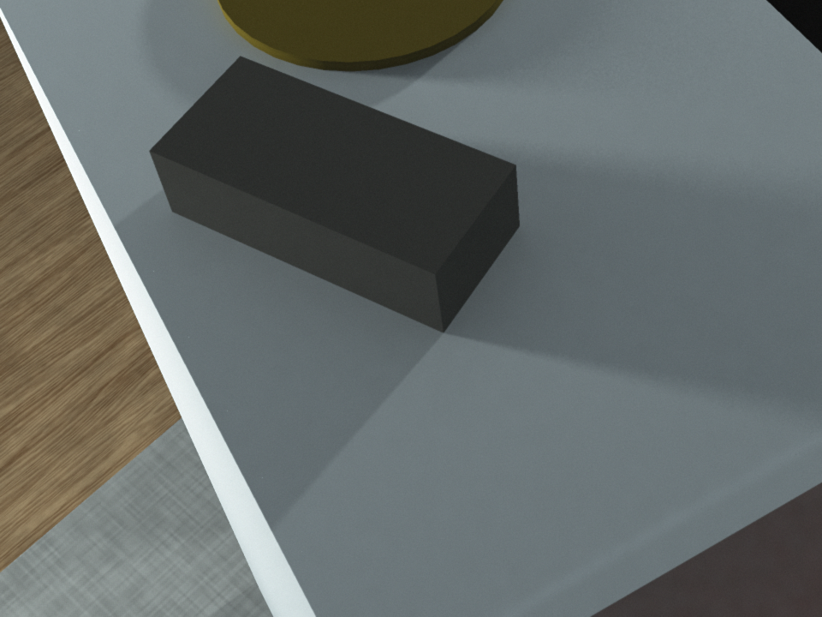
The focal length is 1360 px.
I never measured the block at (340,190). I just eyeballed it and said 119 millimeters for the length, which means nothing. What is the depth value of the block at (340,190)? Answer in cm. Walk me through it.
Real size ≈ 9.5 cm
Opposite edges: (182, 116), (497, 256)
Size in the image = √((497 - 182)² + (256 - 116)²) = 345 px
Depth = focal length × real size / size in the image = 1360 × 9.5 / 345 = 37.4 cm
